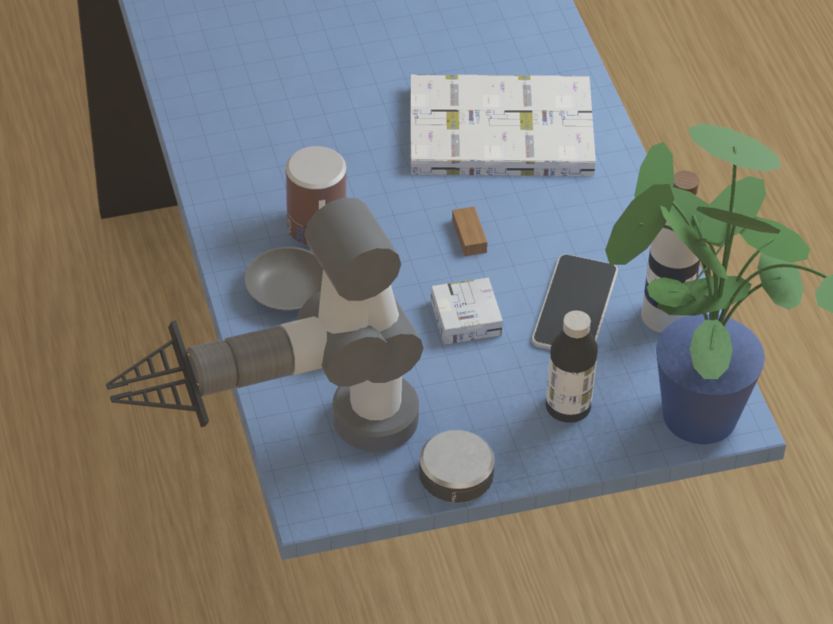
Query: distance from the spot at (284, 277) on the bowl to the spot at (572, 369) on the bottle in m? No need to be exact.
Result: About 0.4 m
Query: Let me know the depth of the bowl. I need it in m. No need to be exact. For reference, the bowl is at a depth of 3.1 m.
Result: 3.1 m
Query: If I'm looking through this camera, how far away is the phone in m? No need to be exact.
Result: About 3.1 m
